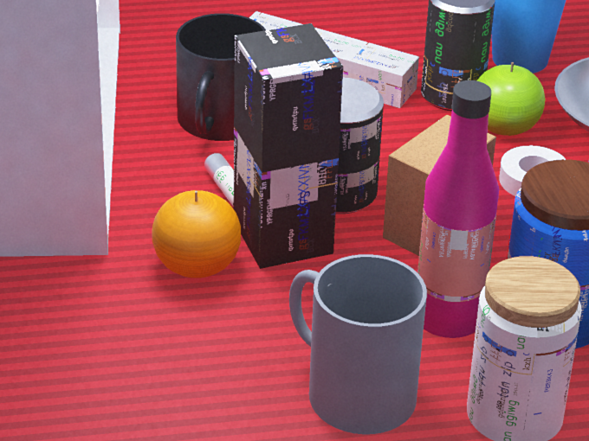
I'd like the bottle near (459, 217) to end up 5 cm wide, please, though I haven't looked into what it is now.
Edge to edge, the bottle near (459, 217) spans 6 cm.
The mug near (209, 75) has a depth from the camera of 158 cm.
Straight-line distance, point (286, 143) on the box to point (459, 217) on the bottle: 17 cm.
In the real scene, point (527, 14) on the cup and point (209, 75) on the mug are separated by 35 cm, point to point.
